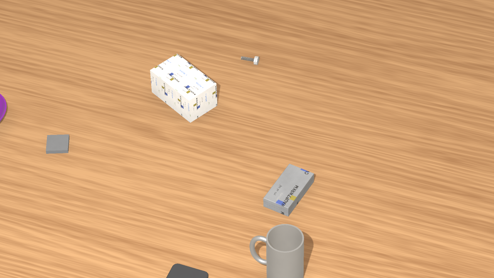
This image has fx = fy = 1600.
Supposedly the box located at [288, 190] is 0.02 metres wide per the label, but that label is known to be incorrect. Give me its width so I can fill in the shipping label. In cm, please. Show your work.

Depth ≈ 323.0 cm
Edge pixels: (276, 180), (300, 198)
Apparent size = √((300 − 276)² + (198 − 180)²) = 30 px
True size = depth × apparent size ÷ focal length = 323.0 × 30 ÷ 1600 = 6.1 cm
